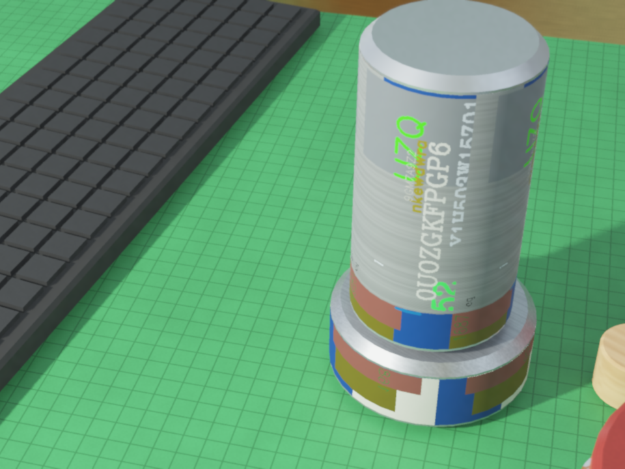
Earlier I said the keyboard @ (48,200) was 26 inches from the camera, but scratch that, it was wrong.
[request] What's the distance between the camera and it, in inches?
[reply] 22.4 inches.
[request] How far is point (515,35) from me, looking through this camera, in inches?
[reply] 16 inches.
